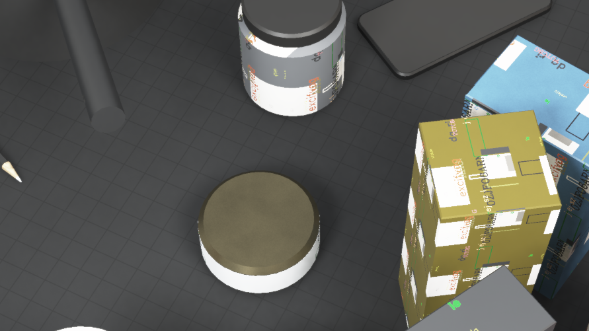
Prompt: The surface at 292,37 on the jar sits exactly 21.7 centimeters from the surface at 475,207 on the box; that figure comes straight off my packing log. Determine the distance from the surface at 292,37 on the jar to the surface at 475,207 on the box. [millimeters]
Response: 217 millimetres

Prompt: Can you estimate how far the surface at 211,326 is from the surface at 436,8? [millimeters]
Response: I get 293 millimetres.

